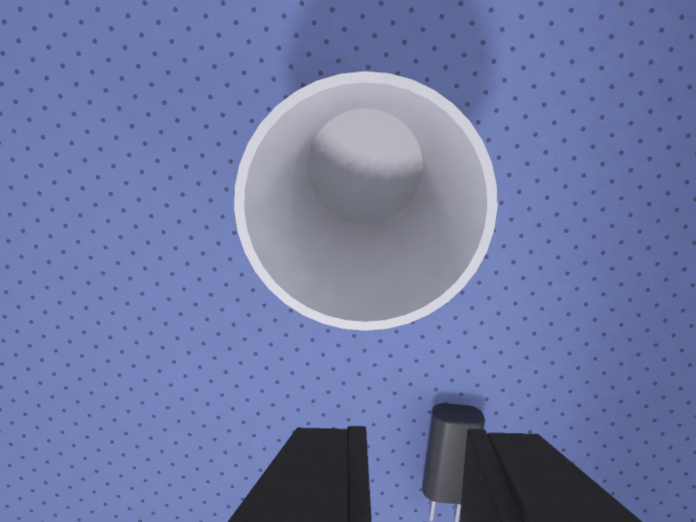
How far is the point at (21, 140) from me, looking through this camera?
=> The camera is separated from the point at (21, 140) by 282 millimetres.
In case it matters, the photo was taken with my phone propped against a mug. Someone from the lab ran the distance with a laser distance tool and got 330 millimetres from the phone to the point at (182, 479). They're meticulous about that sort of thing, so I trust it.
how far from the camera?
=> Seen from the camera, the point at (182, 479) lies at a depth of 330 millimetres.
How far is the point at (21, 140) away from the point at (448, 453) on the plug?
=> As the crow flies, the point at (448, 453) on the plug to the point at (21, 140) is 241 millimetres.
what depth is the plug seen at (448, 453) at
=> Seen from the camera, the plug seen at (448, 453) lies at a depth of 300 millimetres.
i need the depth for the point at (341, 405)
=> Along the camera's viewing axis, the point at (341, 405) is 315 millimetres out.
